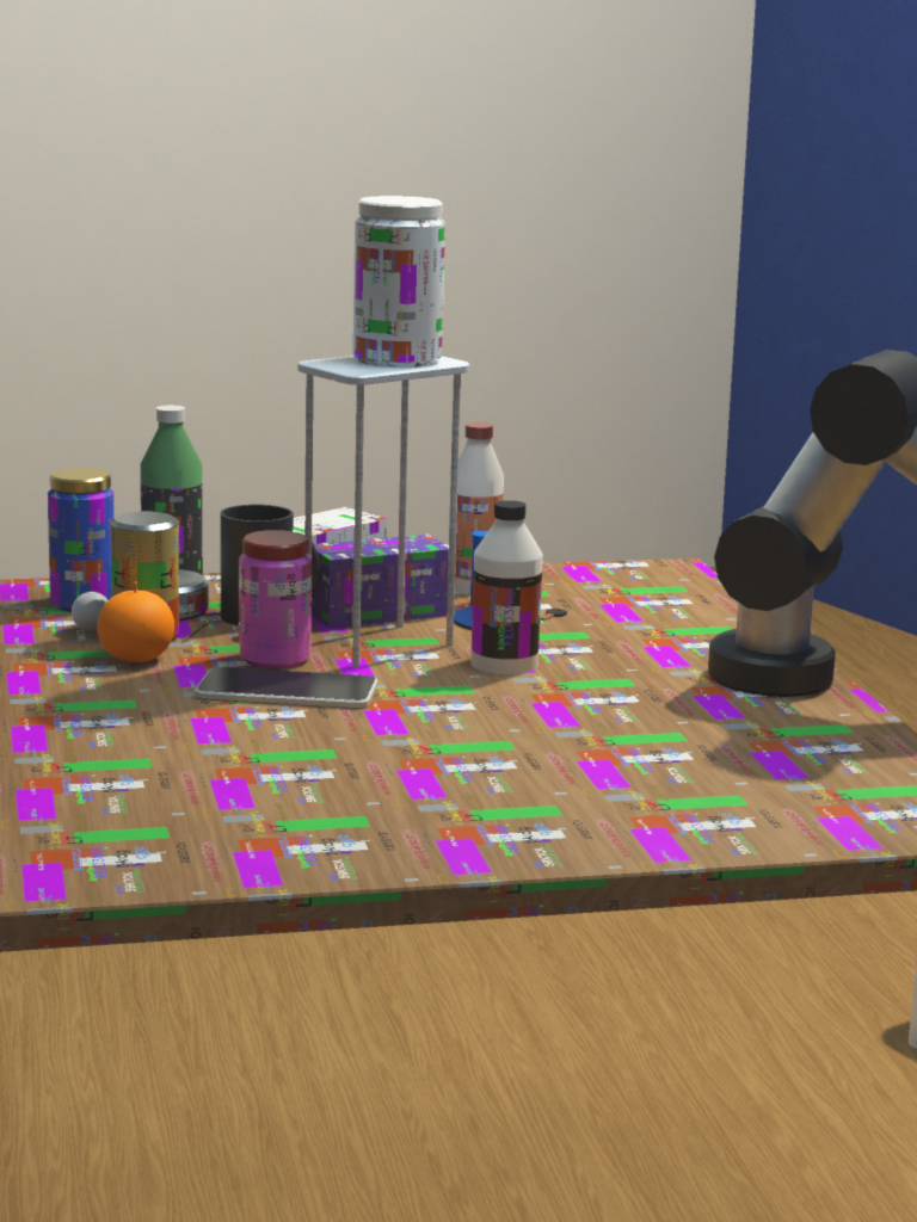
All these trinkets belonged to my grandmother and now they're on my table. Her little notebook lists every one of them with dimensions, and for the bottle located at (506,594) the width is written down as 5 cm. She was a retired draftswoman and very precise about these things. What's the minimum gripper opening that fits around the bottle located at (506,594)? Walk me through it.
Actual size = 5.0 cm (as stated)
Answer: 5.0 cm
